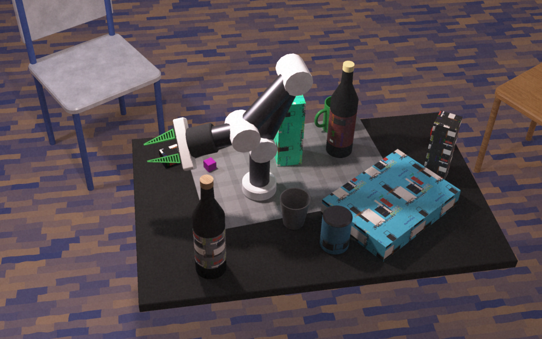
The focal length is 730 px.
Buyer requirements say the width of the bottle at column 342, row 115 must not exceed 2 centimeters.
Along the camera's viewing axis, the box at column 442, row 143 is 194 centimeters out.
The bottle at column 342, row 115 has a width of 7 centimeters.
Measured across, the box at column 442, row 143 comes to 7 centimeters.
